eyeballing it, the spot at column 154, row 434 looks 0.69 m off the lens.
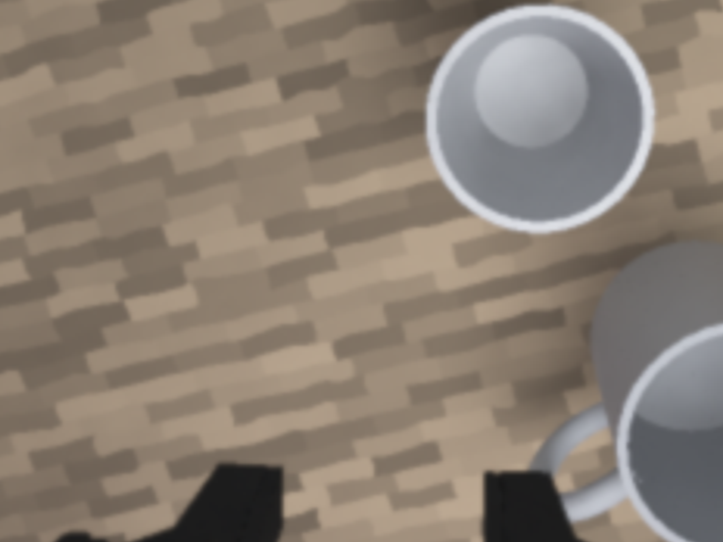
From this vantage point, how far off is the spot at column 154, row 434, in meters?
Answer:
0.47 m
